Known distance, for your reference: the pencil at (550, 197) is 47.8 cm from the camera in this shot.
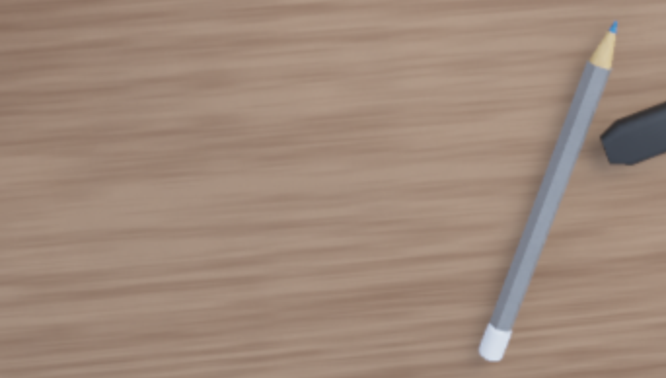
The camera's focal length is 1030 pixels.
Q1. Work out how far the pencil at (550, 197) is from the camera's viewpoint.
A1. 47.8 cm

